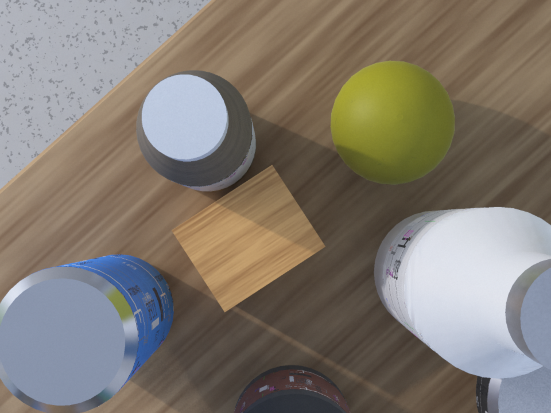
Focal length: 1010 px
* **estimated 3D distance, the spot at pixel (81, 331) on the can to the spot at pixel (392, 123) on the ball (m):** 0.164
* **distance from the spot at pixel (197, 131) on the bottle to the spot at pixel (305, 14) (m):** 0.159
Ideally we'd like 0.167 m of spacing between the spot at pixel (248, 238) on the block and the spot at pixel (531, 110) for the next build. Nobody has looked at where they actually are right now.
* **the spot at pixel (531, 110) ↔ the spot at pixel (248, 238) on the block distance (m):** 0.158
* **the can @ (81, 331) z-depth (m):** 0.355
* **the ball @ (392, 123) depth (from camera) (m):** 0.434
